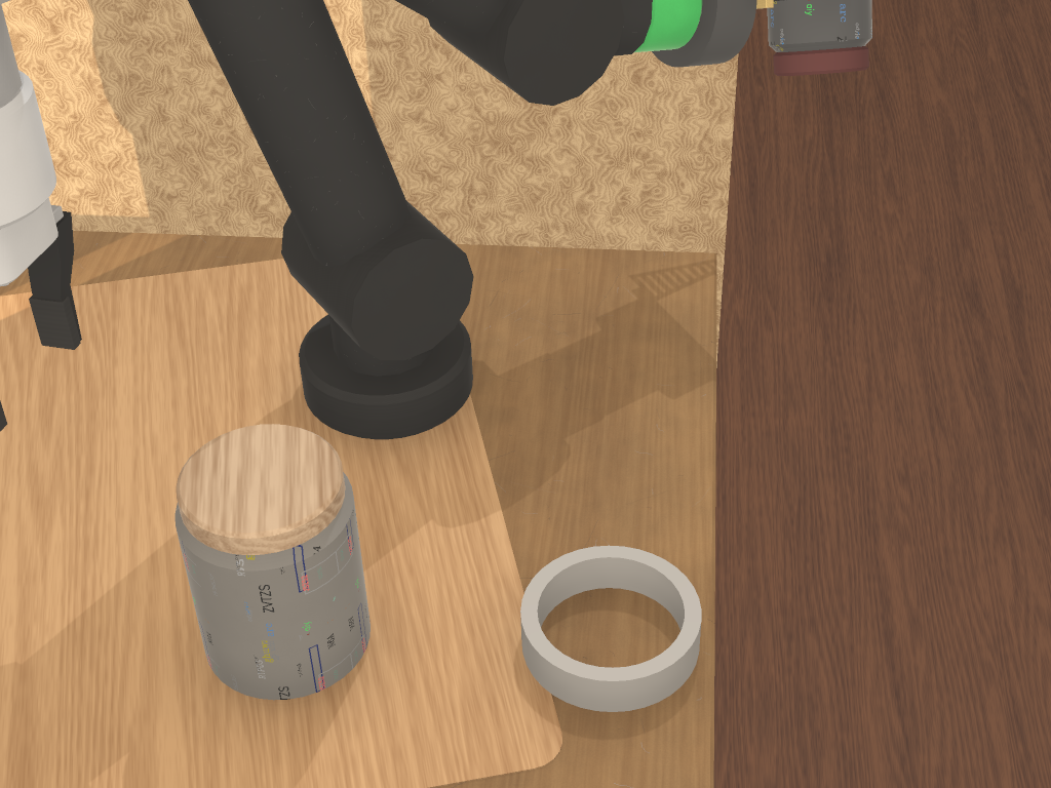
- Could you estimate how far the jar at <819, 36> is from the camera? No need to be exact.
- 100 cm
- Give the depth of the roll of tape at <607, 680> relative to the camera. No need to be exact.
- 79 cm
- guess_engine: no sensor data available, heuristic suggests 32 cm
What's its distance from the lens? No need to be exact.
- 79 cm
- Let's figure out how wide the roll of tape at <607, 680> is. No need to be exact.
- 9 cm
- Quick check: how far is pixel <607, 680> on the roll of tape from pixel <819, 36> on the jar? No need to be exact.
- 45 cm
